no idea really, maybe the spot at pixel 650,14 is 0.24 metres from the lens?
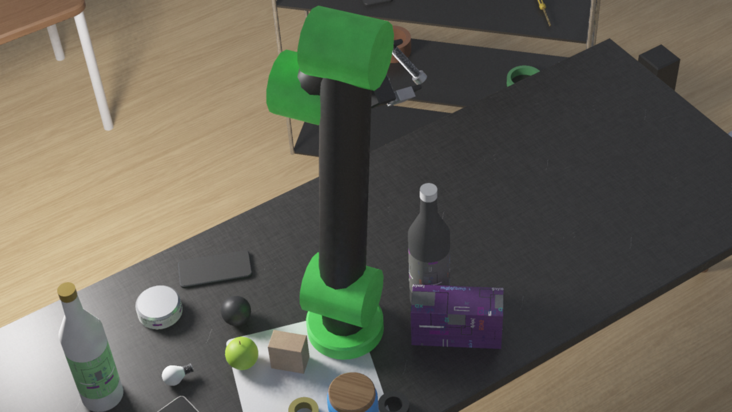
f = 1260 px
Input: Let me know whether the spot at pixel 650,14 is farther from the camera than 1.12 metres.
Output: Yep
